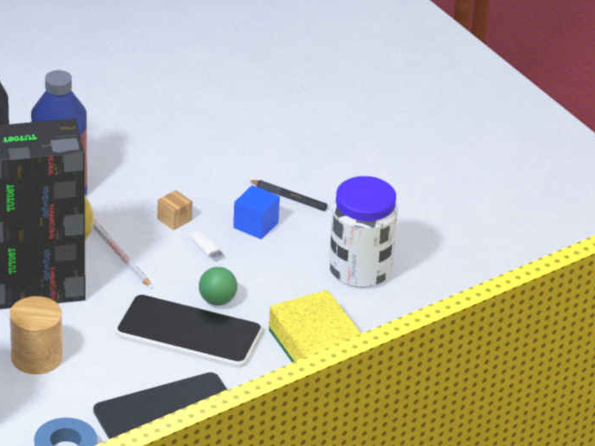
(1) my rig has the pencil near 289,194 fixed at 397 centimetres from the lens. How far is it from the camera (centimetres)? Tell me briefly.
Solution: Seen from the camera, the pencil near 289,194 lies at a depth of 397 centimetres.
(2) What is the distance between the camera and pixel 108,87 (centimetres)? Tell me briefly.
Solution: Pixel 108,87 is at a depth of 417 centimetres.
